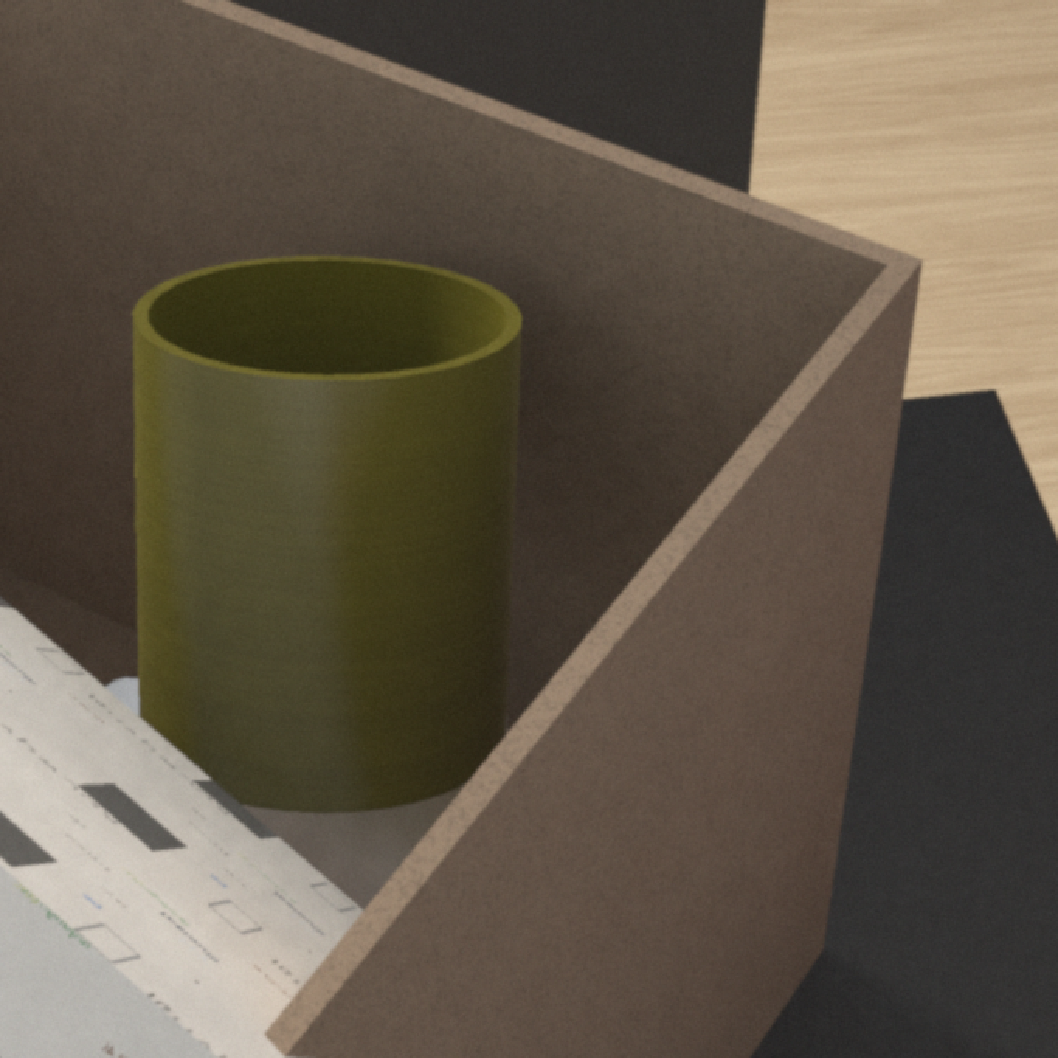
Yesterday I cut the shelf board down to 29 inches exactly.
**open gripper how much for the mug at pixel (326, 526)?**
3 inches

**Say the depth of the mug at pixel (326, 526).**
23.3 inches

